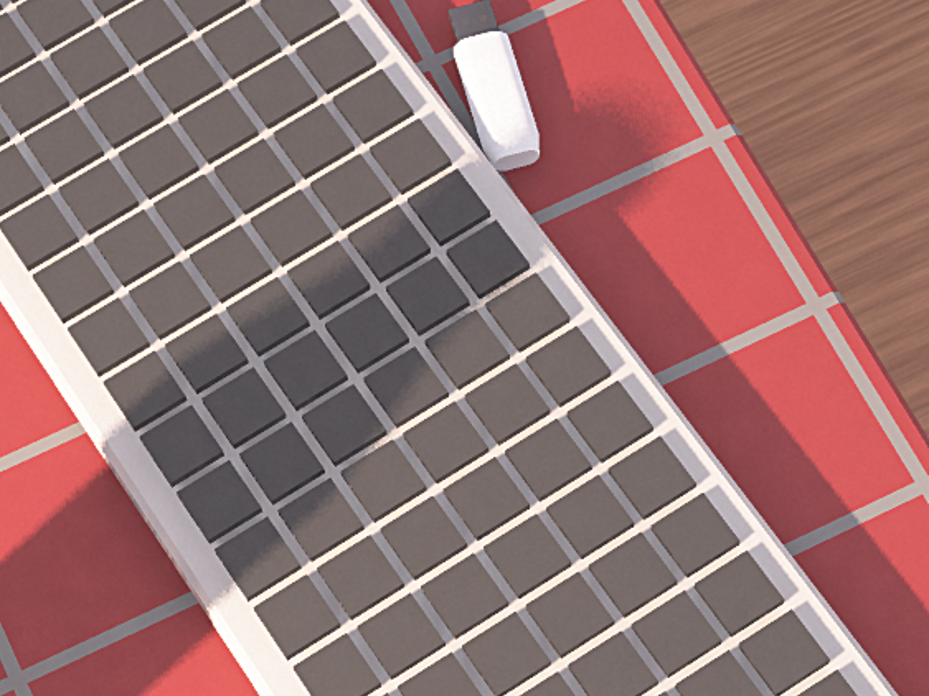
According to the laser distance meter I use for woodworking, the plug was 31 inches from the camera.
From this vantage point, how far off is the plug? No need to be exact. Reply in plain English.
Depth: 31 inches.
